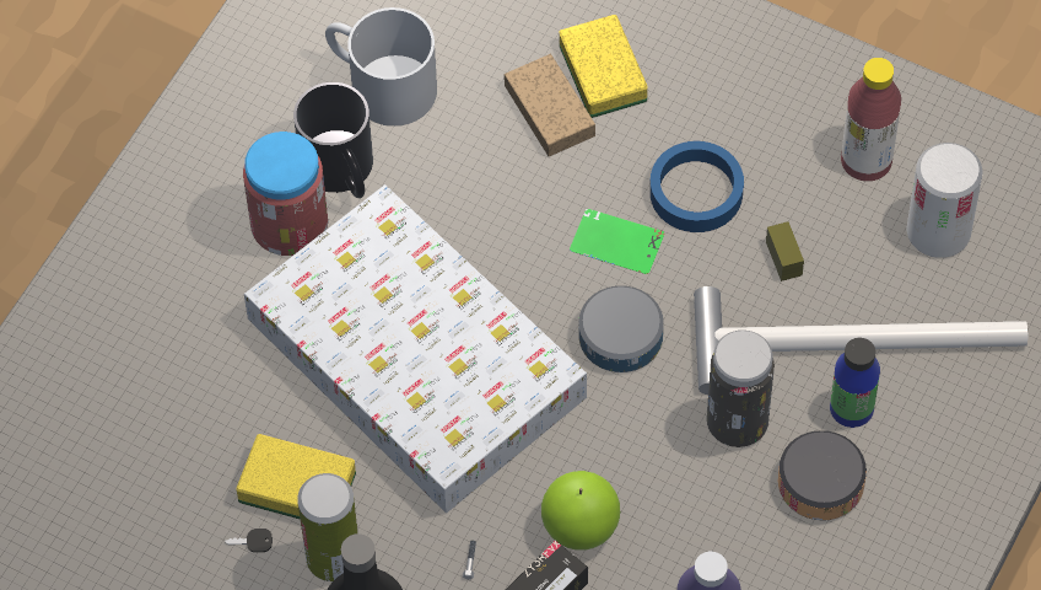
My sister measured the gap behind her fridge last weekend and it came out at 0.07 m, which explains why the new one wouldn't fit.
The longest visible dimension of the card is 0.08 m.
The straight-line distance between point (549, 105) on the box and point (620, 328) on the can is 0.28 m.
